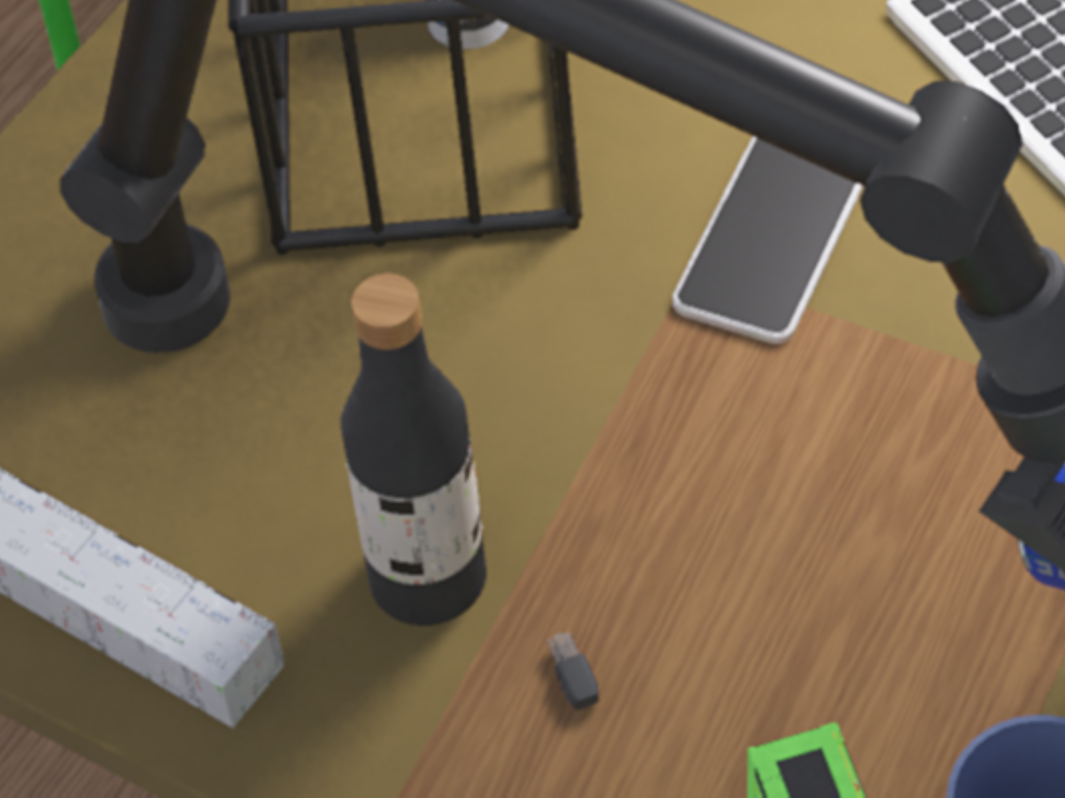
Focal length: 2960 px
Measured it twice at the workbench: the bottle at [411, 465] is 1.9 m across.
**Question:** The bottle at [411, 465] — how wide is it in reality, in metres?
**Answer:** It looks closer to 0.06 m, so I'd double-check that 1.9 m.

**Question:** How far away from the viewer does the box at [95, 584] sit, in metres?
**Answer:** Roughly 1.46 m from the viewpoint.

